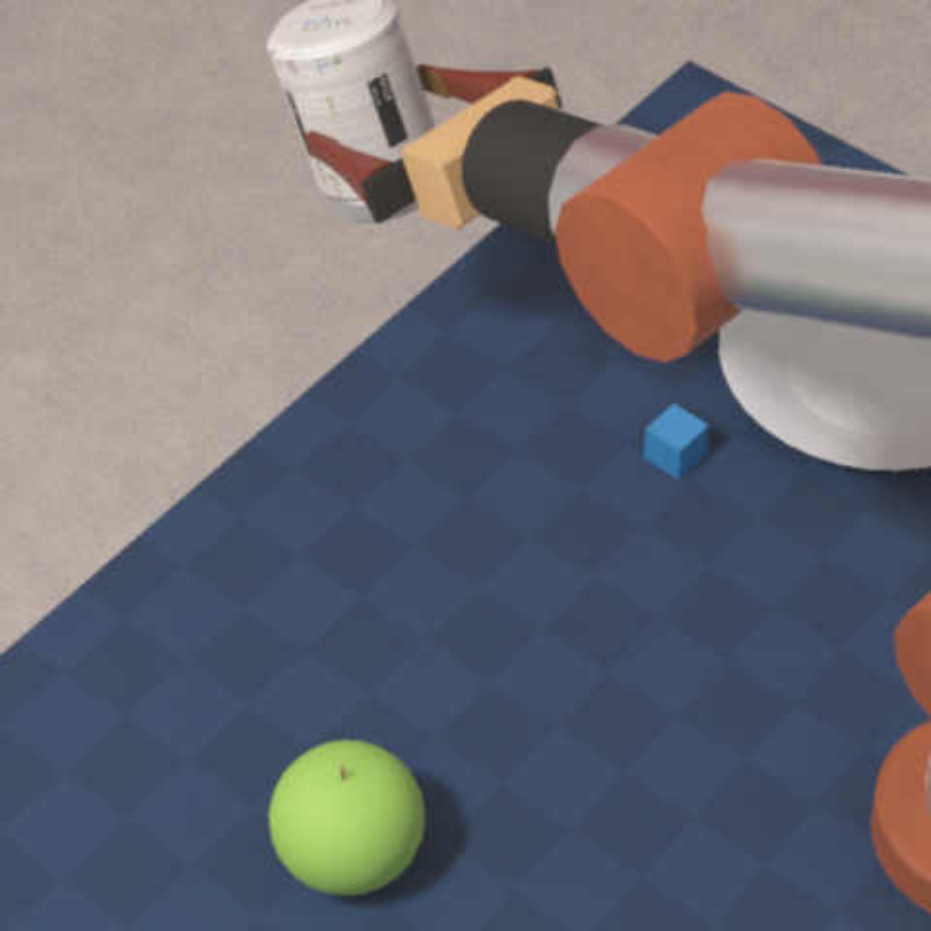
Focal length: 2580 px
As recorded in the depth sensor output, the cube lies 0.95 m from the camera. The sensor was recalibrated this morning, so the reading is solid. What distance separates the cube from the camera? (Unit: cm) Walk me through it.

Distance = 95.0 cm (given)
So the depth is 95.0 cm.
